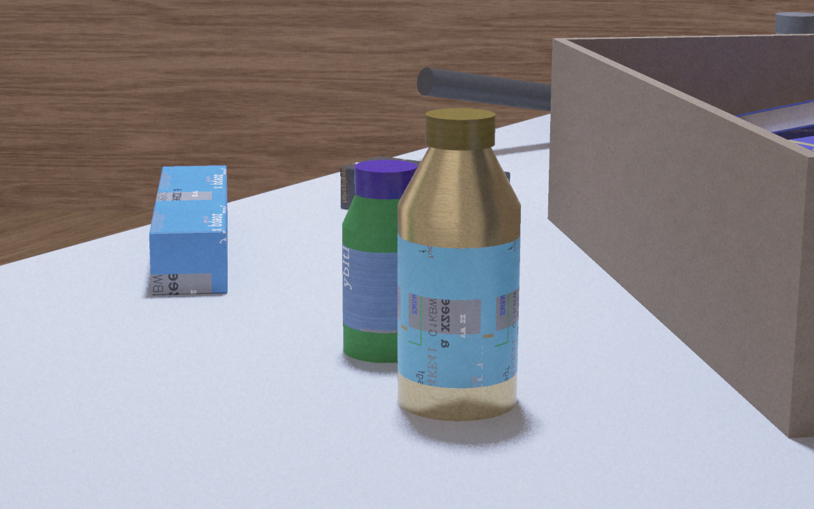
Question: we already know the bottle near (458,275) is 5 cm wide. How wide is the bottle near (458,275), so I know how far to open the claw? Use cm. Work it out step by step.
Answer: True size = 5.0 cm (as stated)
So the width is 5.0 cm.
